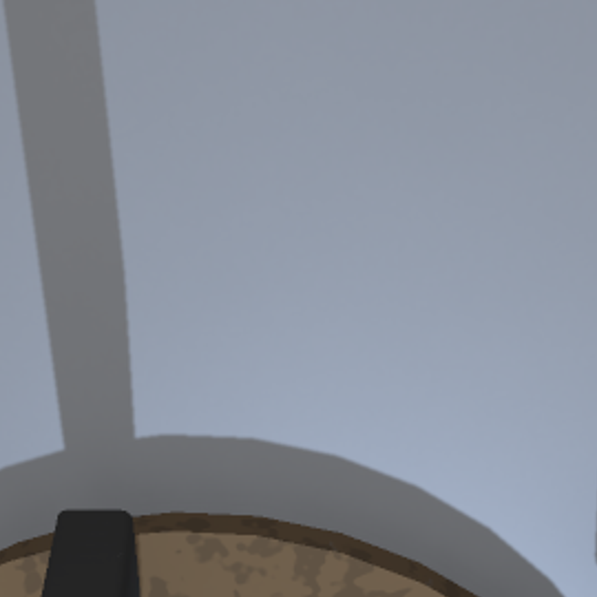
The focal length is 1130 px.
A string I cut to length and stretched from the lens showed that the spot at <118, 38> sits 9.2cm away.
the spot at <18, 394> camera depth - 10.2cm
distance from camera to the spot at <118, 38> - 9.2cm
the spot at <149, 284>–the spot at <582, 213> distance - 3.7cm
